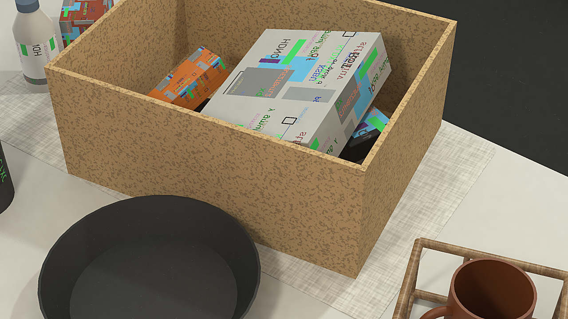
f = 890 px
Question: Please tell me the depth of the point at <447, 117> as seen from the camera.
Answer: 251.3 centimeters

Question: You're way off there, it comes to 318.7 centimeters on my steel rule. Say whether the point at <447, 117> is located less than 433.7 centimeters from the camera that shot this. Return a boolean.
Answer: True

